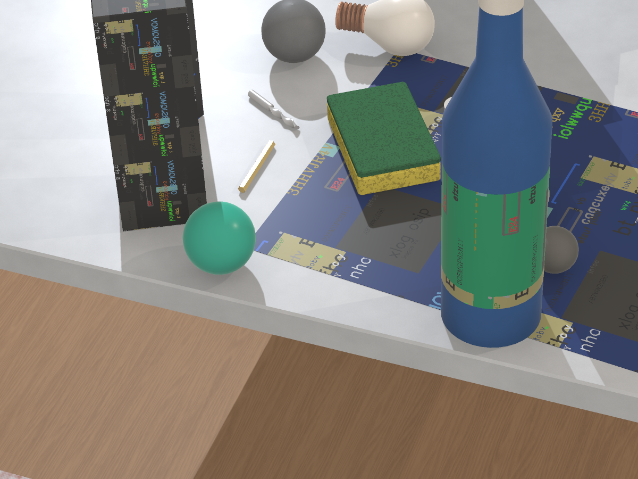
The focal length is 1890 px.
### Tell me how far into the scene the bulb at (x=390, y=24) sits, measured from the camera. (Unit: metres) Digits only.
1.64

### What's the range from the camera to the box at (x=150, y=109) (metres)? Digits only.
1.44

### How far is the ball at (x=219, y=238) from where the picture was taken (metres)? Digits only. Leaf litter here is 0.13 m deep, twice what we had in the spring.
1.44

